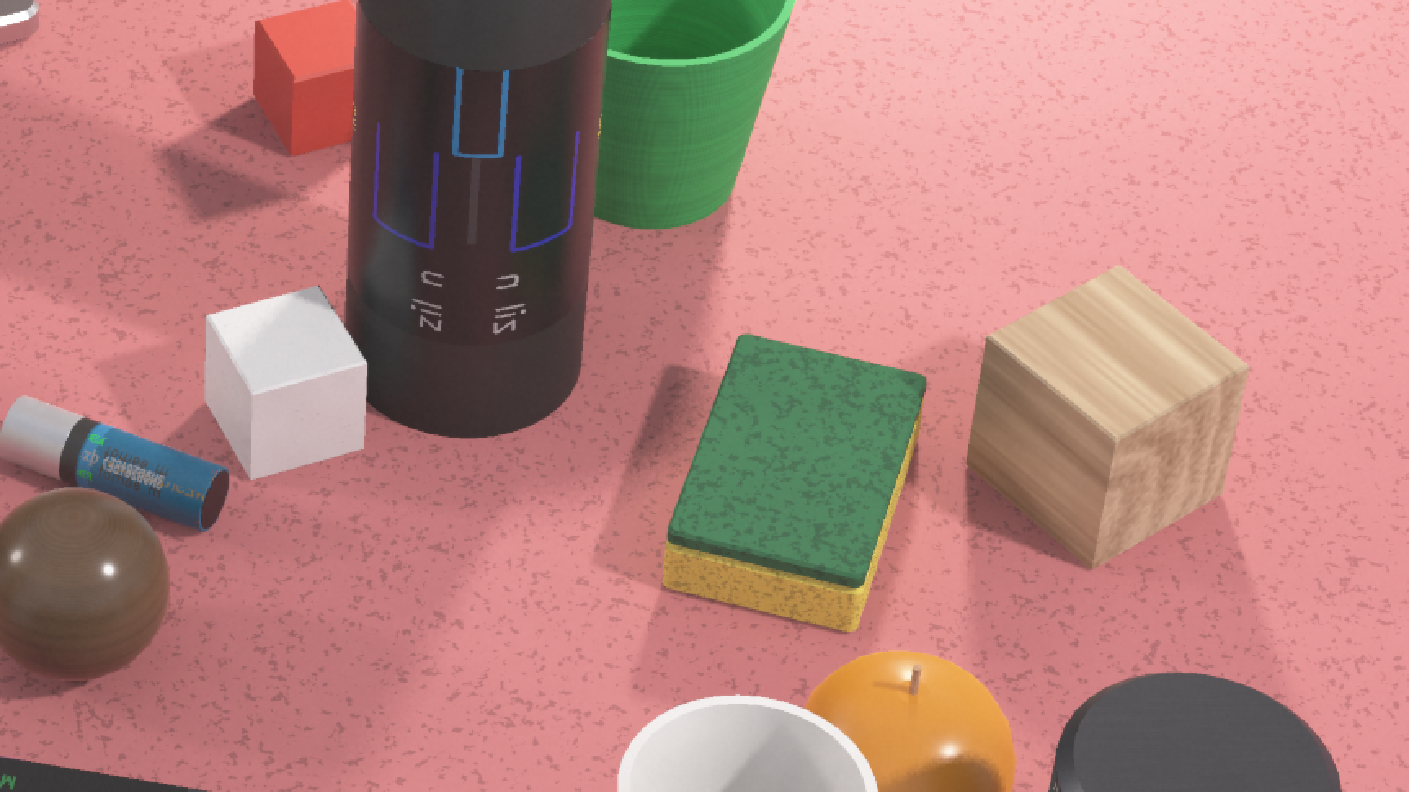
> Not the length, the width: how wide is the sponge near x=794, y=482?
approximately 0.2 feet
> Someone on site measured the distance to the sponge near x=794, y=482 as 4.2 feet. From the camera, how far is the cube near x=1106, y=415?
approximately 4.1 feet
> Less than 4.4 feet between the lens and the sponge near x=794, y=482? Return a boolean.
true
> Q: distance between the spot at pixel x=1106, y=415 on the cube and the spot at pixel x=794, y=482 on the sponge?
approximately 0.3 feet
